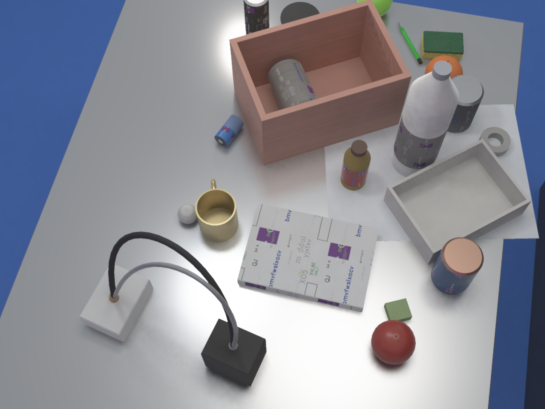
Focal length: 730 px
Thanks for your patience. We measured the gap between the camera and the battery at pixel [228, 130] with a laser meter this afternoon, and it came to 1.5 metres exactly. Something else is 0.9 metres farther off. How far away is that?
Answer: 2.4 metres
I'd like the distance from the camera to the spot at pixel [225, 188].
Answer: 1.48 metres
